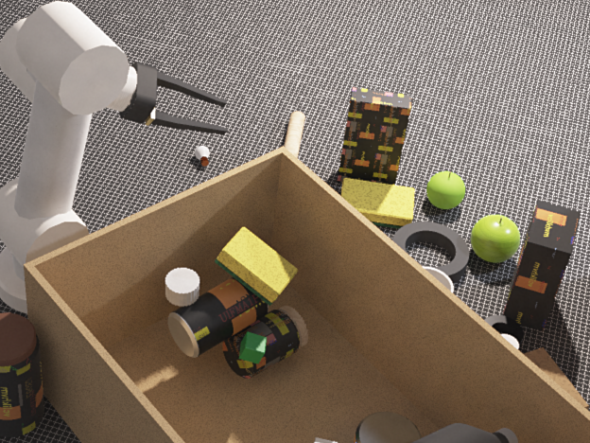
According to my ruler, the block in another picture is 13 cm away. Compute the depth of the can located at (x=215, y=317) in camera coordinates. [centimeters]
151 cm
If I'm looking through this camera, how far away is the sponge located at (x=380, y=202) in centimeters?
184 cm
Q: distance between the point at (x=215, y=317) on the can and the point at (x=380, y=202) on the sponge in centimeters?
43 cm
